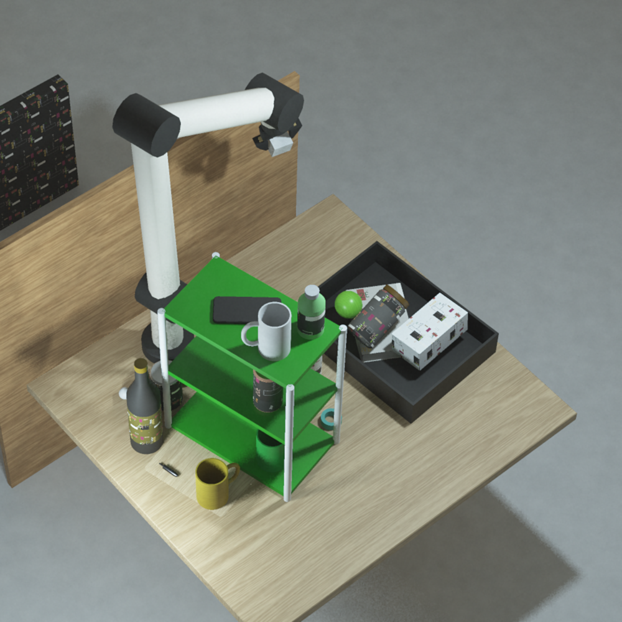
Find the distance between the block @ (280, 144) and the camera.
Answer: The depth is 4.5 m.
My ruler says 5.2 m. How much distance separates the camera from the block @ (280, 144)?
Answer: That's 5.2 m.
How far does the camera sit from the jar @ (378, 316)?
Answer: The depth is 5.19 m.
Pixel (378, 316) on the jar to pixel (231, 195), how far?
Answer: I get 0.71 m.
